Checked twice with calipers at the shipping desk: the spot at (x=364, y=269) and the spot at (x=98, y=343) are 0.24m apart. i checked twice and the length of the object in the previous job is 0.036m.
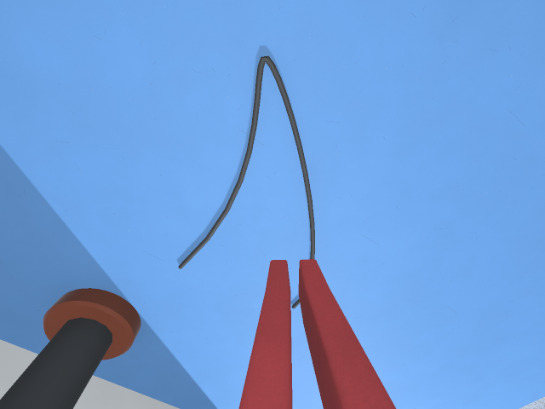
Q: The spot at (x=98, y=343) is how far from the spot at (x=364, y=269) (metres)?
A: 0.24m, going by the figure you gave.
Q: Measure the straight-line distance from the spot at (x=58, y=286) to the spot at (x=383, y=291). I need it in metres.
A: Straight line: 0.303m.
